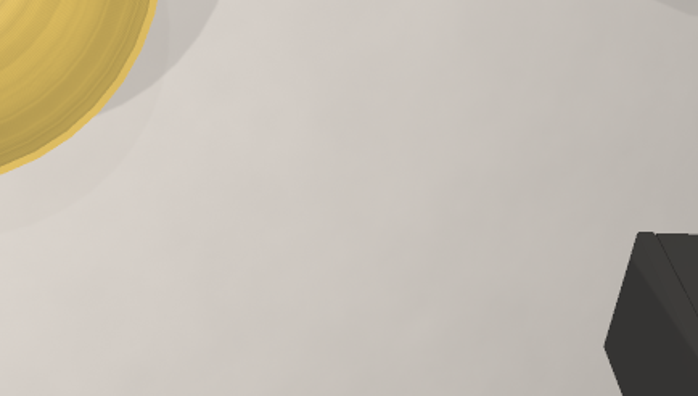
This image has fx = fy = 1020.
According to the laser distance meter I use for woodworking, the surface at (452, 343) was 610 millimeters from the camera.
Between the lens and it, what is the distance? 610 millimeters.
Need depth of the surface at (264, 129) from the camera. About 491 millimeters.
